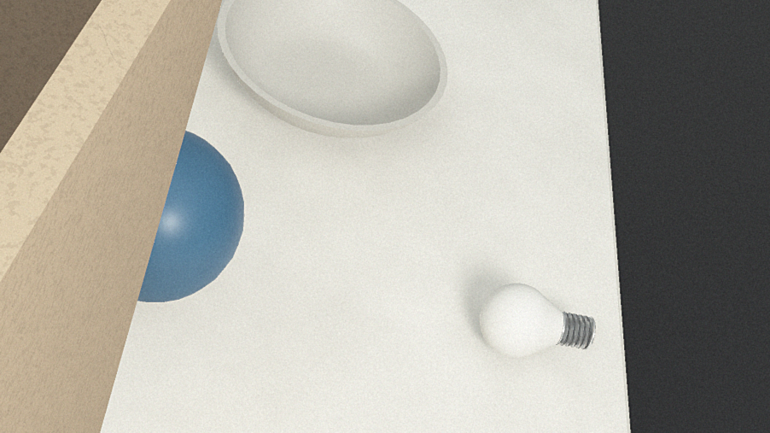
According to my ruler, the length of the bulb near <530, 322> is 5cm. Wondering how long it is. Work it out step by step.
True size = 5.0 cm (your figure)
So the length is 5.0 cm.
